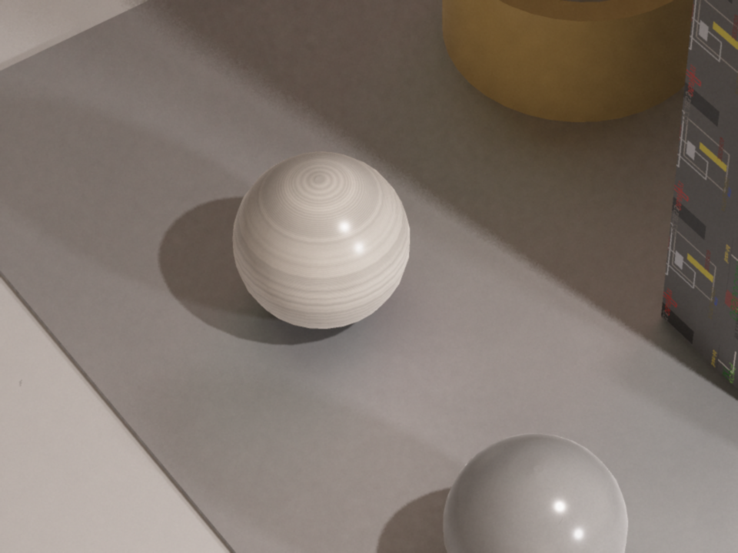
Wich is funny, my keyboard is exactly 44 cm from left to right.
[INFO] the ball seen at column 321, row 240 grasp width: 5.6 cm
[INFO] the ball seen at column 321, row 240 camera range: 93.8 cm
